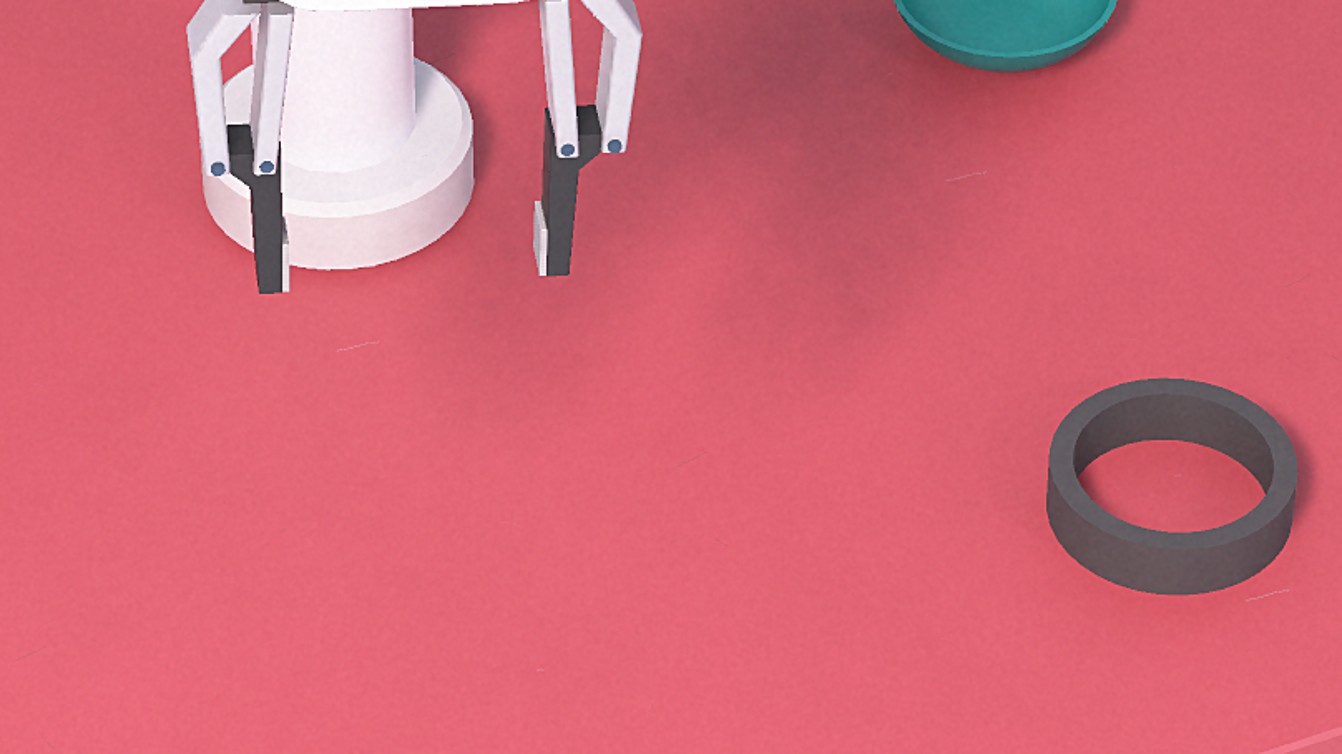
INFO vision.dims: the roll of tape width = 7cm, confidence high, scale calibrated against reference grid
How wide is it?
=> 7cm
